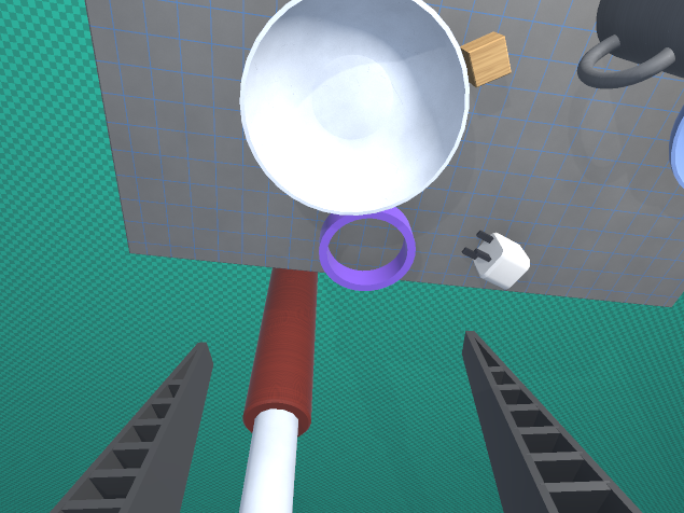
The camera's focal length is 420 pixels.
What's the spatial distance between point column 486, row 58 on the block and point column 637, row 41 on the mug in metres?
I'd say 0.093 meters.
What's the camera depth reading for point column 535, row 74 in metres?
Roughly 0.332 meters.
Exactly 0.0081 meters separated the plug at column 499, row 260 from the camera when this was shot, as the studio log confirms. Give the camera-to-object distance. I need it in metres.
That 0.0081 meters doesn't fit this picture. I'd estimate 0.386 meters.
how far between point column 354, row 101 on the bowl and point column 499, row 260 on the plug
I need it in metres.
Straight line: 0.191 meters.
